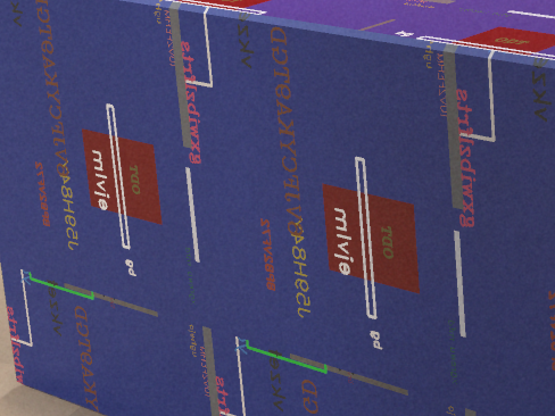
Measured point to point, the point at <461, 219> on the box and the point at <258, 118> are 3.7 centimetres apart.
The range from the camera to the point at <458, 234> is 24.7 centimetres.
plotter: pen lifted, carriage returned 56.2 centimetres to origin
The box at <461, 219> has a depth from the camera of 24.6 centimetres.
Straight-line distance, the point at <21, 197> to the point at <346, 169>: 7.6 centimetres.
